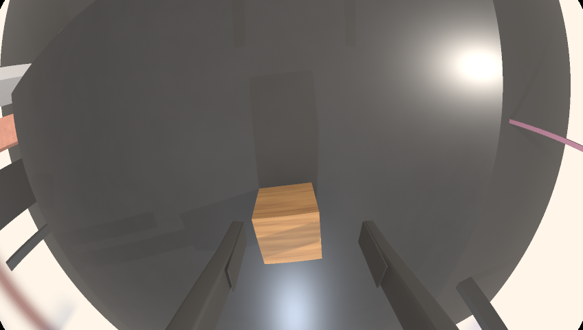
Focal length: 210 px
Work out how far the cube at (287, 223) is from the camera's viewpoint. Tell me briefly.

14.2 cm, roughly.

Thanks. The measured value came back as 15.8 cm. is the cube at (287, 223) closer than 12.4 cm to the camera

no

